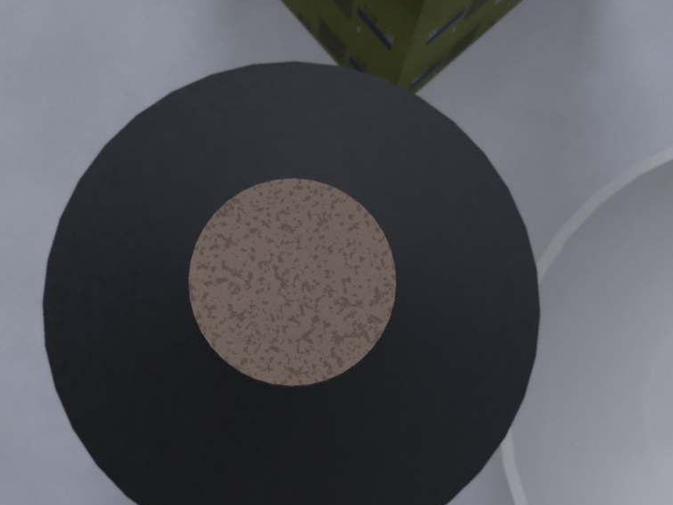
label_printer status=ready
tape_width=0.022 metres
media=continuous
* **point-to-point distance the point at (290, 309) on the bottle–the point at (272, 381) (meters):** 0.011
